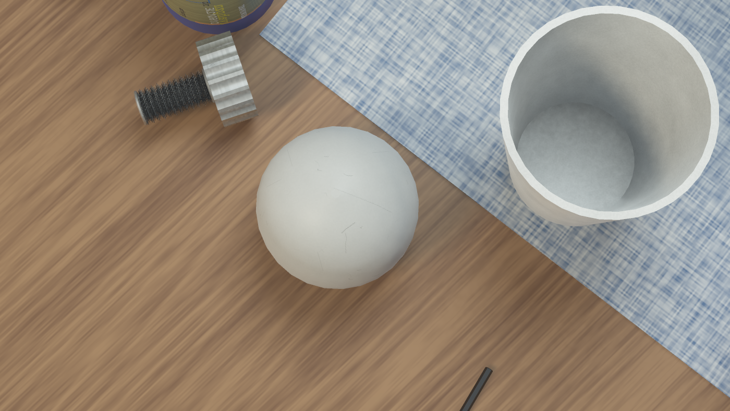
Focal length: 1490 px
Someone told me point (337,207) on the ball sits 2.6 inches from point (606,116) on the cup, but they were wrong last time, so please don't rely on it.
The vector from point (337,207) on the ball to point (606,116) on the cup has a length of 5.5 inches.
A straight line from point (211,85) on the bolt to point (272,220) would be 2.6 inches long.
